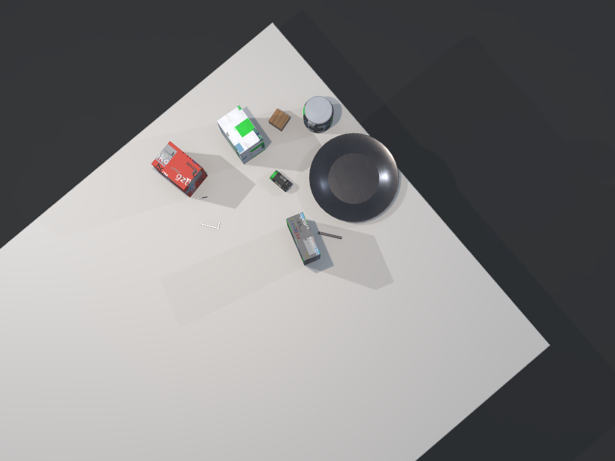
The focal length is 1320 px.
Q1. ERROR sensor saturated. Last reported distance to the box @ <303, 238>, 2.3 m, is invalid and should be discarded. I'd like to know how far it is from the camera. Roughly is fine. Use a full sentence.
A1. The range from the camera to the box @ <303, 238> is 2.9 m.

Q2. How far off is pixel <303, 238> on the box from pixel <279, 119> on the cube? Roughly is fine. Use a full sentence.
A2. As the crow flies, pixel <279, 119> on the cube to pixel <303, 238> on the box is 0.3 m.

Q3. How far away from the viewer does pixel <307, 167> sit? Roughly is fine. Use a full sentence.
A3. Pixel <307, 167> is at a depth of 3.1 m.

